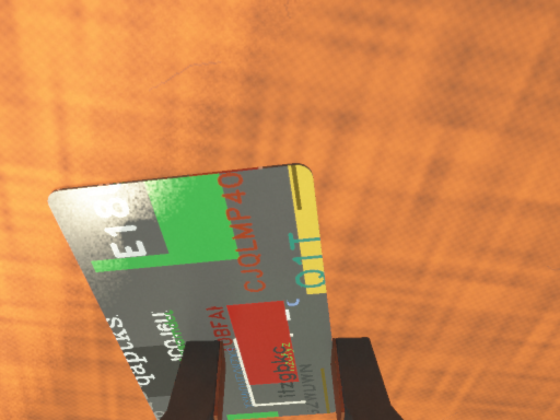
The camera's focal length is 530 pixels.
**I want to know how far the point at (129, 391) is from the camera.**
approximately 0.149 m

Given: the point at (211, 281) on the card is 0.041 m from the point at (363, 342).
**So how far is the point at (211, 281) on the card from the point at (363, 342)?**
0.041 m

